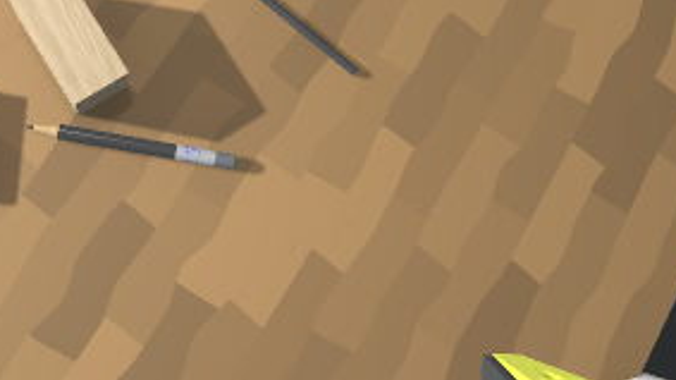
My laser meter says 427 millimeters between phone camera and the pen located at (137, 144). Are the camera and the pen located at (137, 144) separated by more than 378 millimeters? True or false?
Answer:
true
